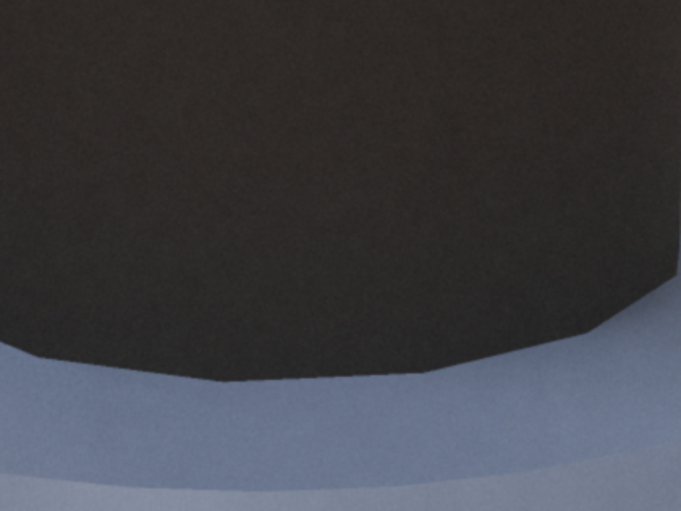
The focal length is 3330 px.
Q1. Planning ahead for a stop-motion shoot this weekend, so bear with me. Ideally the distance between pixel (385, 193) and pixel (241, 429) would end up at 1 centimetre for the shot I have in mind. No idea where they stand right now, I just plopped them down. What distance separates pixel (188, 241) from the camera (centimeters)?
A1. 24

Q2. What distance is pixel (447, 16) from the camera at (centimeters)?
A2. 23

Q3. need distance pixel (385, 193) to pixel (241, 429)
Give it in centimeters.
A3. 2

